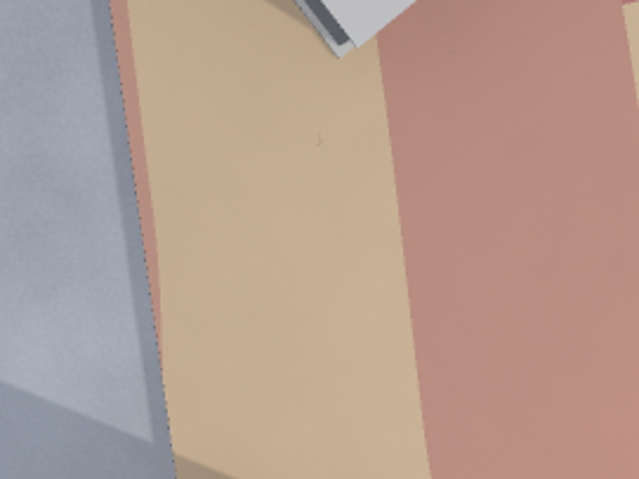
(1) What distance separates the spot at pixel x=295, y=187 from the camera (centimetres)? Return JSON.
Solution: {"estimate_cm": 31}
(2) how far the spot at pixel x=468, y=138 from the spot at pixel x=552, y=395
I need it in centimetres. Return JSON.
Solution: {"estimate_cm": 5.9}
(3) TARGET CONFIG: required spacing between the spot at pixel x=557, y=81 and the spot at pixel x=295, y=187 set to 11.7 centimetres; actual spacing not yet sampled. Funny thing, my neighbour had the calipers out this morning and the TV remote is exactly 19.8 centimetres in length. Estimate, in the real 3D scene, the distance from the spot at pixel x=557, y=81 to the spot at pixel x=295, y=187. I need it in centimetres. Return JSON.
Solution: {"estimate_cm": 6.1}
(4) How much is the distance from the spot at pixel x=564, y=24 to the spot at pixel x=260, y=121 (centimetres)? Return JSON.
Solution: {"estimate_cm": 6.9}
